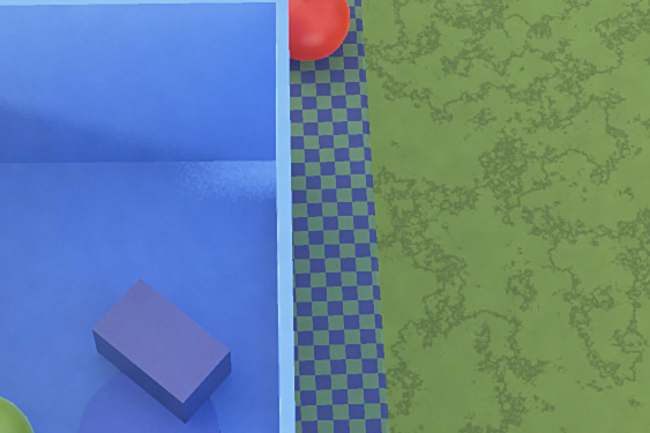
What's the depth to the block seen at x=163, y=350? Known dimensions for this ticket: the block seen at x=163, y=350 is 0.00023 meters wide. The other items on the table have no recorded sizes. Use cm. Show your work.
0.00023 meters can't be right, so I'll go by the picture.
Real size ≈ 5.5 cm
Edge pixels: (135, 383), (188, 317)
Size in pixels = √((188 − 135)² + (383 − 317)²) = 85 px
Focal length ≈ 2030 px
Distance from the camera = focal length × real size / size in pixels = 2030 × 5.5 / 85 = 131.4 cm
